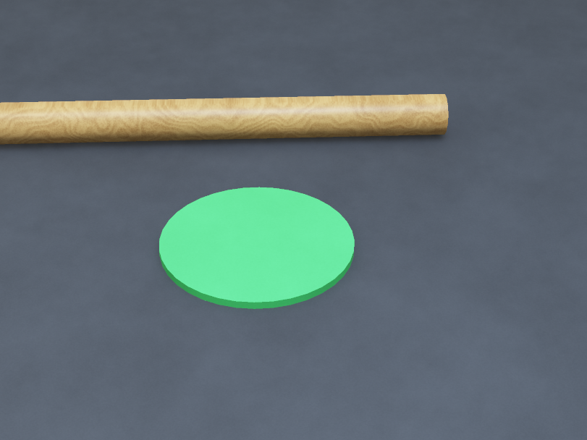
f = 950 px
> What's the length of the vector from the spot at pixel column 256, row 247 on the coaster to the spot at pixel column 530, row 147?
7.7 in
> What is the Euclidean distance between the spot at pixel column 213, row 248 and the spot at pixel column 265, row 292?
1.7 in
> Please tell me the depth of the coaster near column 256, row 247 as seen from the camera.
19 in
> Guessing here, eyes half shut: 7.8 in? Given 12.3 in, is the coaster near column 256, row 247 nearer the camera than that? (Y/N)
N
